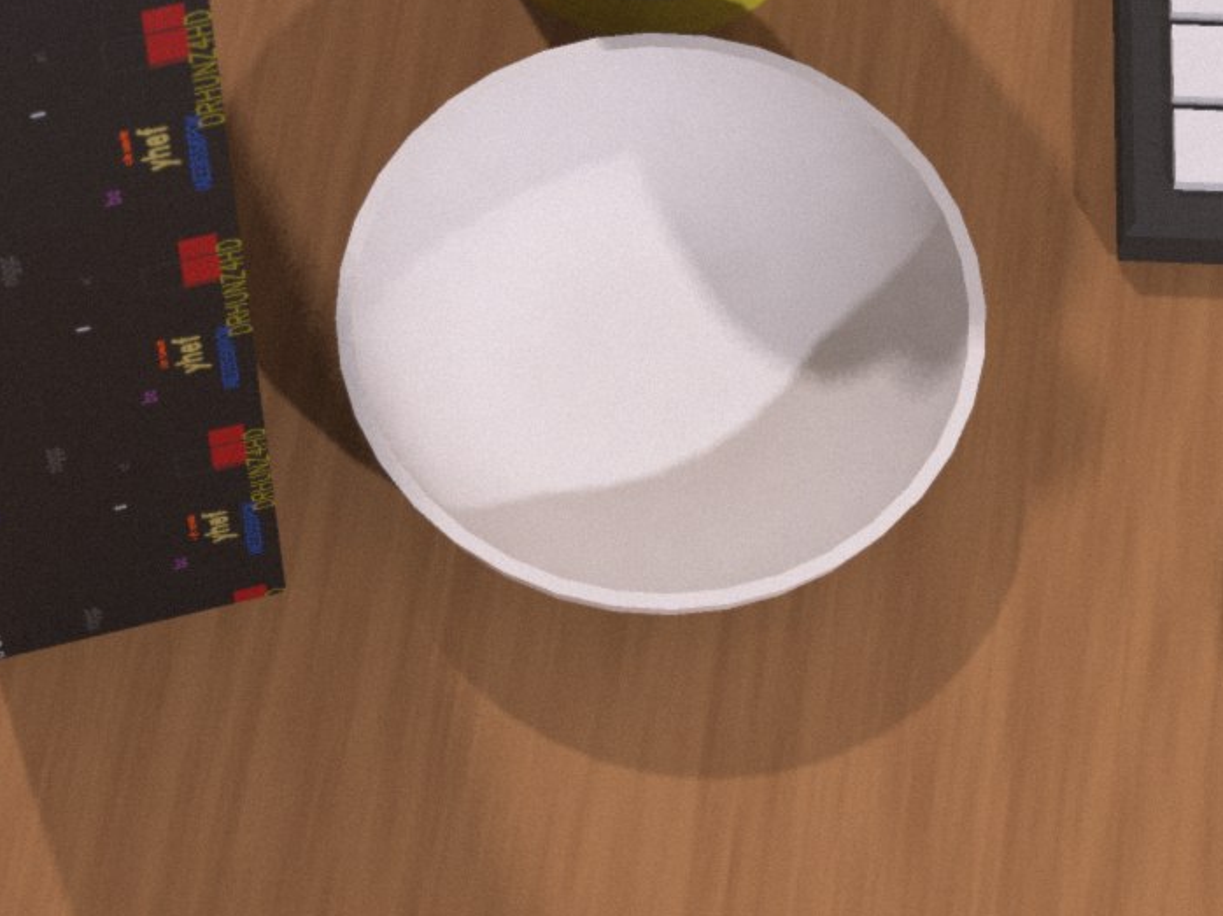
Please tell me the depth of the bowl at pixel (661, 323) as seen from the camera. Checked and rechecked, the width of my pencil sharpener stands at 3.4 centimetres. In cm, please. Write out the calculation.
Actual span ≈ 11.9 cm
Edge pixels: (337, 324), (983, 324)
Apparent span = 983 − 337 = 646 px
Focal length ≈ 4150 px
Distance = focal length × actual span / apparent span = 4150 × 11.9 / 646 = 76.4 cm
